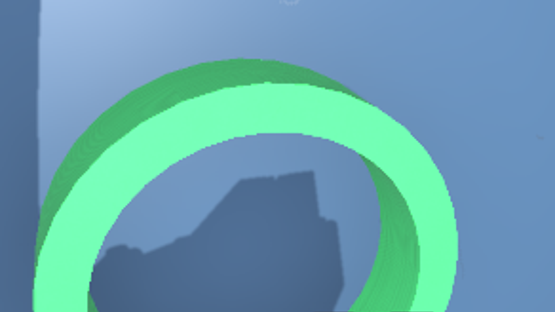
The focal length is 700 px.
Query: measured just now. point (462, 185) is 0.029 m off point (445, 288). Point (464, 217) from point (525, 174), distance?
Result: ~0.019 m.
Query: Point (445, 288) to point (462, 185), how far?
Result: 0.029 m.
